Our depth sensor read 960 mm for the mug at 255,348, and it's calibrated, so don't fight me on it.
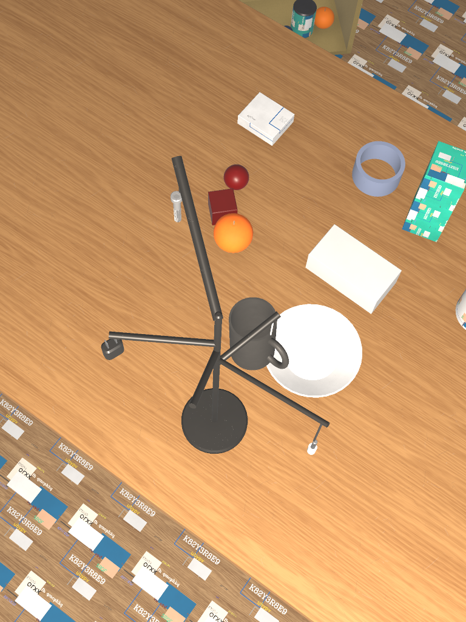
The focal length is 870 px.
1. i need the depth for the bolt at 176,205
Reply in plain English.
The scene depth at the bolt at 176,205 is 846 mm.
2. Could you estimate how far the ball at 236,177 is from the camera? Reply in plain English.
In camera coordinates, the ball at 236,177 has a depth of 1216 mm.
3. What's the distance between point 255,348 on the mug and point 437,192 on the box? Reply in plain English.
Between point 255,348 on the mug and point 437,192 on the box, the distance is 346 mm.
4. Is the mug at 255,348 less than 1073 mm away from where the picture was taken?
yep
